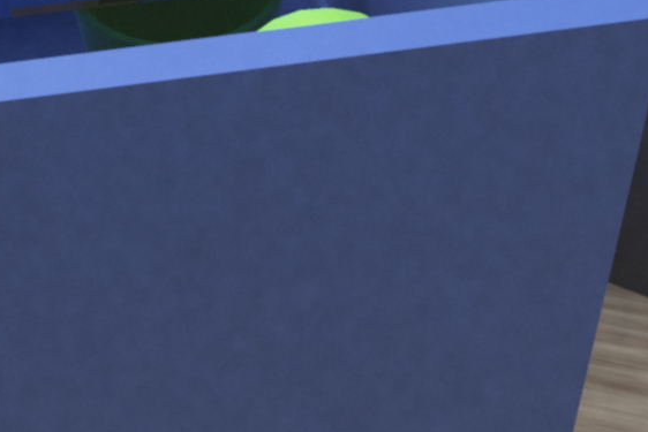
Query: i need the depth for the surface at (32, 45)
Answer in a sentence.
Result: The camera is 68 cm from the surface at (32, 45).
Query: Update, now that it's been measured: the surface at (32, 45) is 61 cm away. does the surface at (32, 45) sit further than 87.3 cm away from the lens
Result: No.
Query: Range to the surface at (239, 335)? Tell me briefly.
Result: Depth: 38.1 cm.
